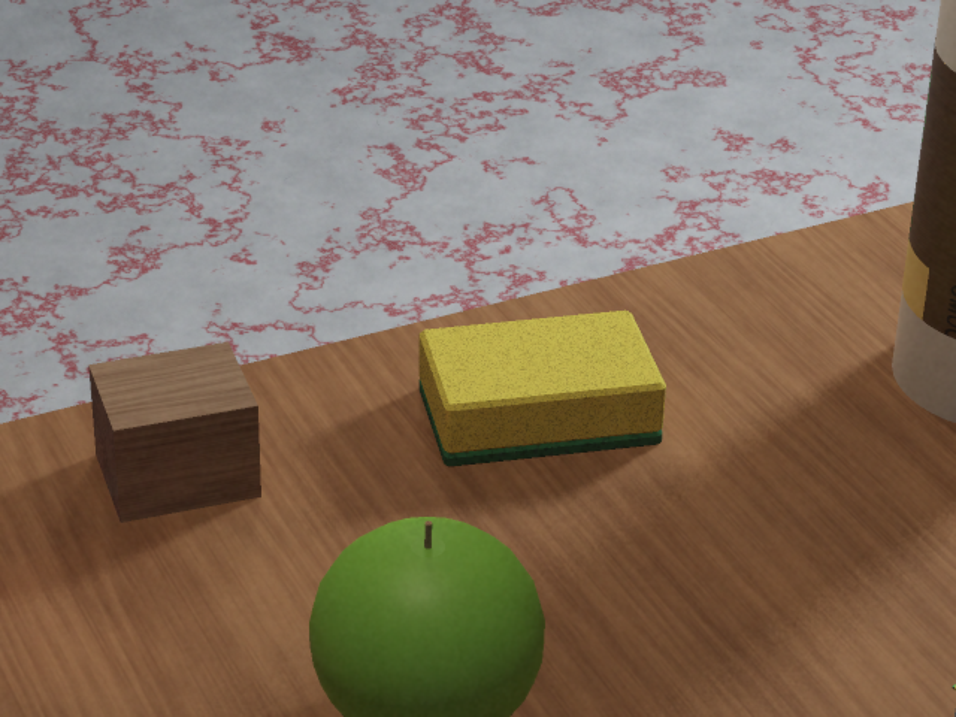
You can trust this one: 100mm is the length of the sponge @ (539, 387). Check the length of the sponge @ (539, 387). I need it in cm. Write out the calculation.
Real size ≈ 10.0 cm (as stated)
There's nothing to calculate: the length is 10.0 cm.
